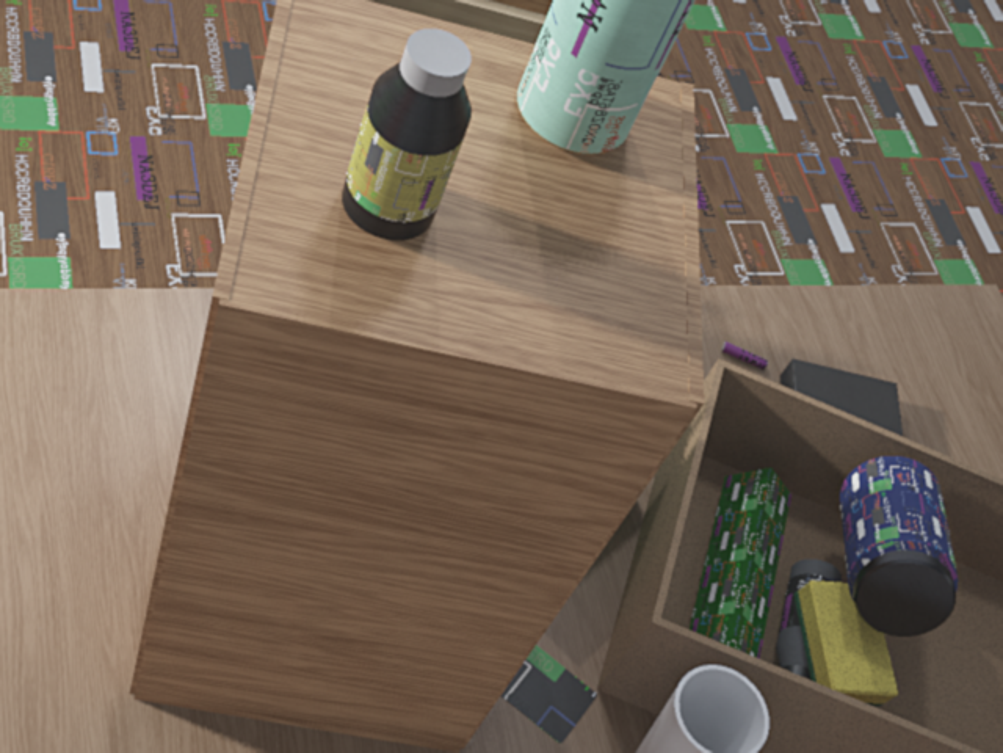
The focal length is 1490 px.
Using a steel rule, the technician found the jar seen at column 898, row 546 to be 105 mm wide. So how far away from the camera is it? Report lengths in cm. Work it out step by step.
Actual size = 10.5 cm (as stated)
Edges: (845, 552), (951, 541)
Apparent size = √((951 − 845)² + (552 − 541)²) = 107 px
Distance = focal length × actual size / apparent size = 1490 × 10.5 / 107 = 146.2 cm
